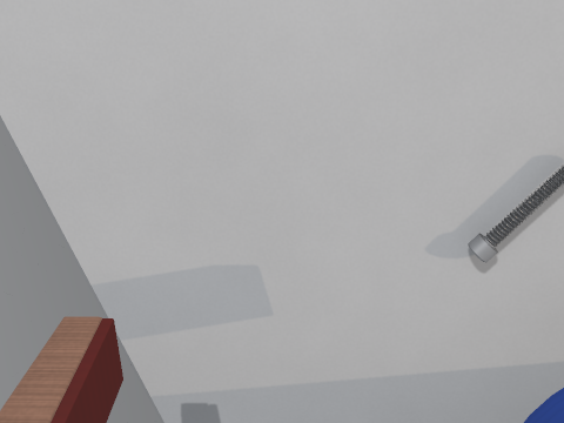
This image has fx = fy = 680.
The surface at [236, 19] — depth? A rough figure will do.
The surface at [236, 19] sits about 6 inches away.
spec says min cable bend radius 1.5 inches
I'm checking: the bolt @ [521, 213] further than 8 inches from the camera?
No
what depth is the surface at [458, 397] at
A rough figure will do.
About 7 inches from the camera.
